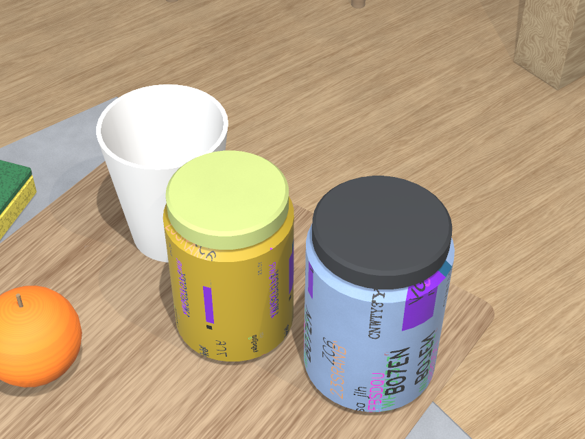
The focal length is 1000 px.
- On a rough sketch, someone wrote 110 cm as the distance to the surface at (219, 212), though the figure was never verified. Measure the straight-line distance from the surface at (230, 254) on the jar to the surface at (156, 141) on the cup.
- 16.7 cm.
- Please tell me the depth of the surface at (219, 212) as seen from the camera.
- 56.6 cm.
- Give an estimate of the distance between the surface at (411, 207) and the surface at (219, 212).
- 10.8 cm.
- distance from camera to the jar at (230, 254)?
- 56.7 cm.
